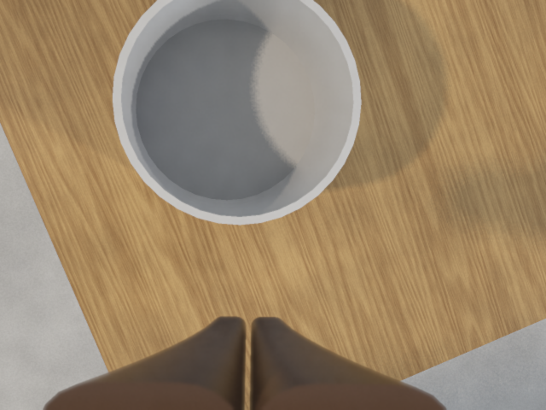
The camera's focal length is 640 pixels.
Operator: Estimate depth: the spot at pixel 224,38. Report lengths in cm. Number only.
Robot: 30.1
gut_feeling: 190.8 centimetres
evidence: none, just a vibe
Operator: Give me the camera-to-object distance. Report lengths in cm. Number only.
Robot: 30.1
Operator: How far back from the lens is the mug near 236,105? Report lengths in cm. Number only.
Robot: 30.5
